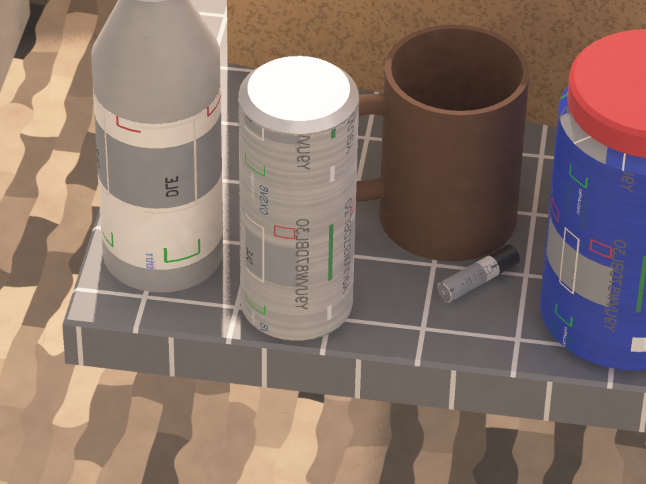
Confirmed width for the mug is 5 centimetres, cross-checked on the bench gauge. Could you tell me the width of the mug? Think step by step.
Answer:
Actual span ≈ 5.0 cm (as stated)
So the width is 5.0 cm.
